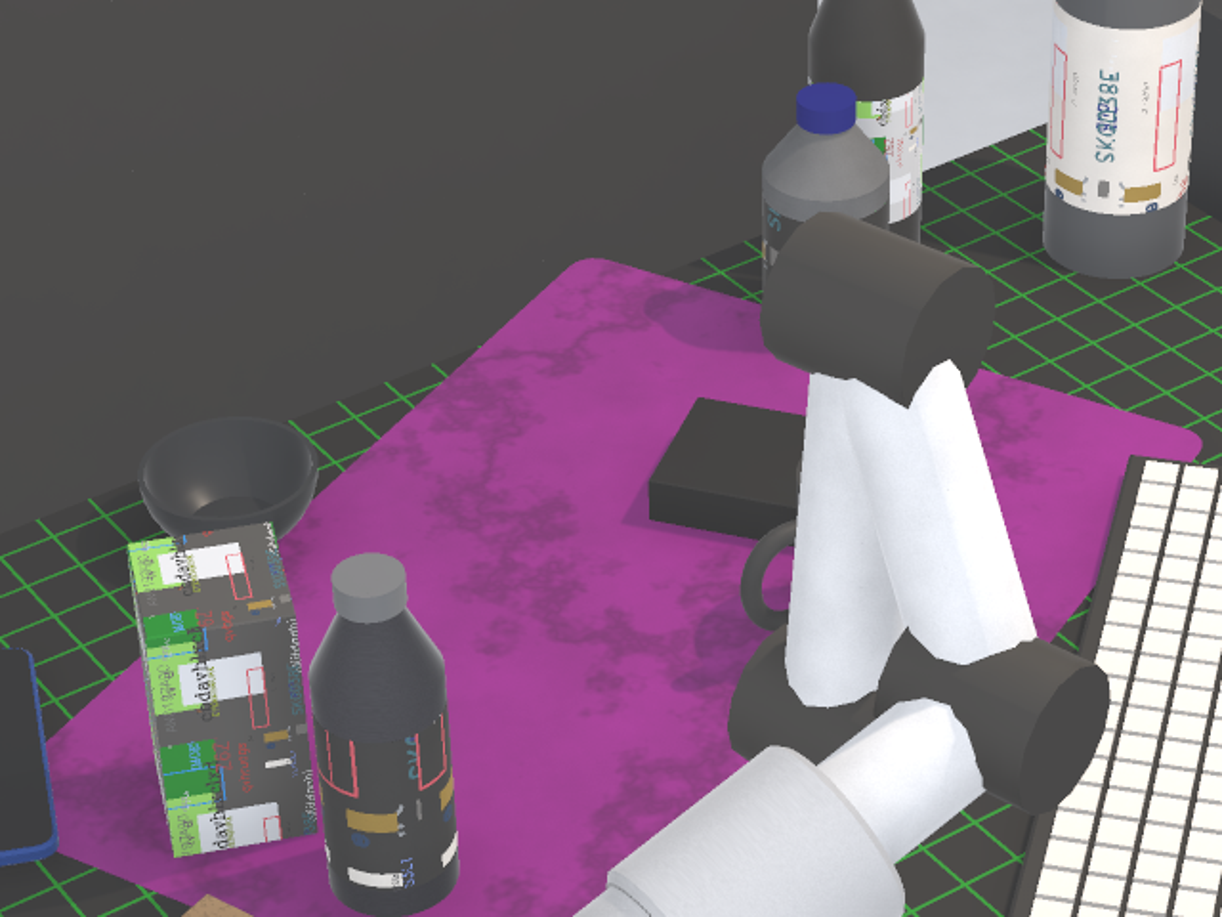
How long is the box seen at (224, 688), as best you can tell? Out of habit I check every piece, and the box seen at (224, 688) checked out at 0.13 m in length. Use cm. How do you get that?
Physical size = 13.0 cm (as stated)
No estimate is needed, so the answer is 13.0 cm.
